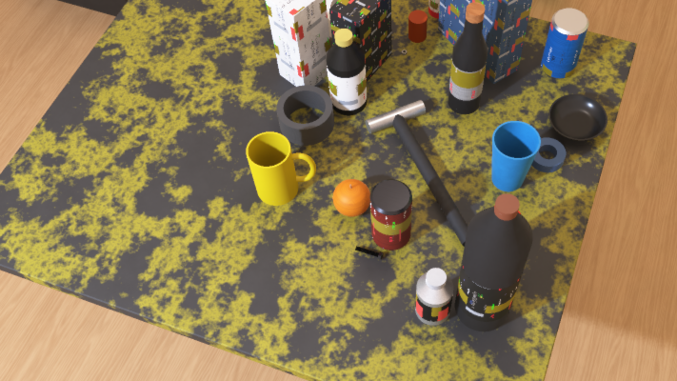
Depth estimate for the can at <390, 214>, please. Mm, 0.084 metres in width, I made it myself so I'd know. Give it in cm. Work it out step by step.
True size = 8.4 cm (given)
Edges: (370, 214), (410, 214)
Size in the image = 410 - 370 = 40 px
Focal length ~ 750 px
Depth = focal length * true size / size in the image = 750 * 8.4 / 40 = 157.5 cm
